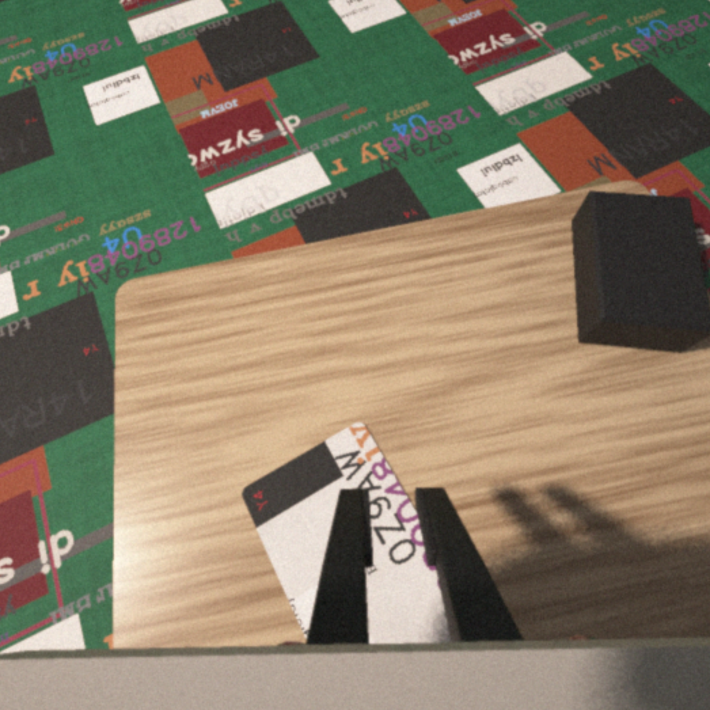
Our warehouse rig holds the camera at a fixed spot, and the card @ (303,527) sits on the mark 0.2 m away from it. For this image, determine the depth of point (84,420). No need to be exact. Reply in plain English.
The distance between the lens and point (84,420) is 0.23 m.

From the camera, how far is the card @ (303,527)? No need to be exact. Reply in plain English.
The card @ (303,527) has a depth from the camera of 0.2 m.

